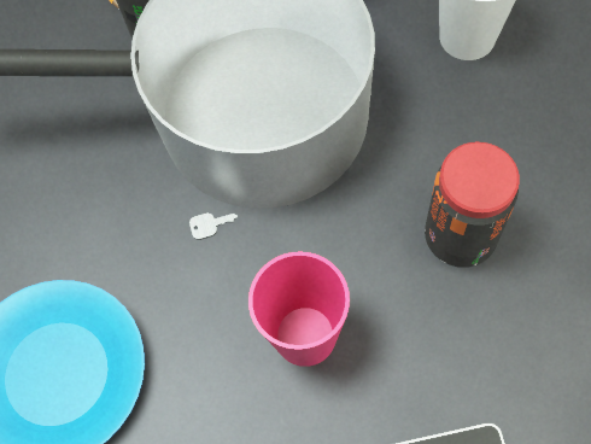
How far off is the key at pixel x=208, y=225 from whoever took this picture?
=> 0.763 m
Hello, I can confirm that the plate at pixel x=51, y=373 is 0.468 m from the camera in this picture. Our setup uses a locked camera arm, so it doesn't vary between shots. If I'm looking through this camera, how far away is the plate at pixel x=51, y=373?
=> 0.468 m
